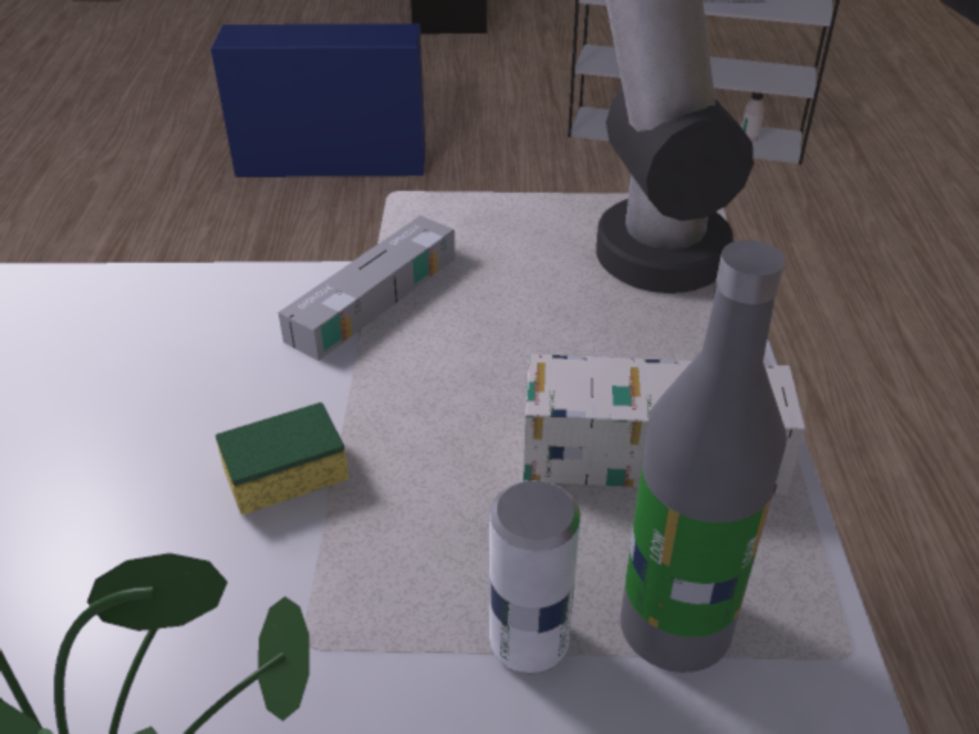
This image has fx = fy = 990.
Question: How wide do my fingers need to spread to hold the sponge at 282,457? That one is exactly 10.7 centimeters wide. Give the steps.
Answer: Real size = 10.7 cm, as given
Answer: 10.7 cm
